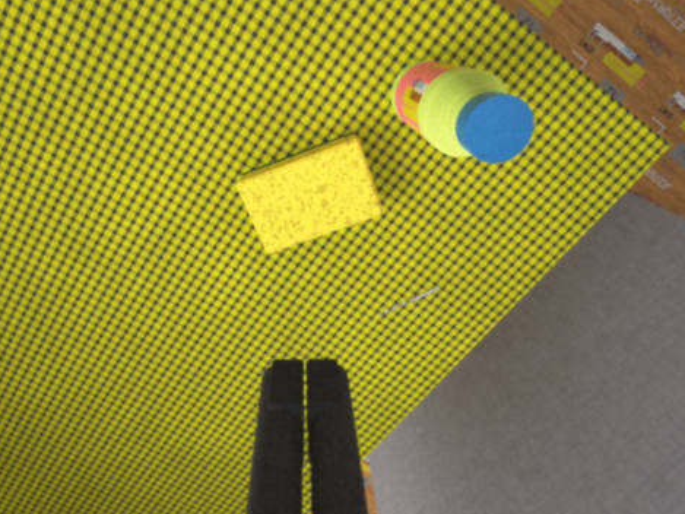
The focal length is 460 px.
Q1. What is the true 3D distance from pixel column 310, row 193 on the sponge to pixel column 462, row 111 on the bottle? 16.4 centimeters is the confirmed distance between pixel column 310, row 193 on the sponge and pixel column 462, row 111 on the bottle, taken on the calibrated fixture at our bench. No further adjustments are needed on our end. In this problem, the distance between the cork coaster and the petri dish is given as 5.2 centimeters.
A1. I get 16.4 centimeters.

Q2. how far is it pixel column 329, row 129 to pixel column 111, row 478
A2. 49.2 centimeters

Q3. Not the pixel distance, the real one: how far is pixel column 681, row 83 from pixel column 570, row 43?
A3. I get 34.6 centimeters.

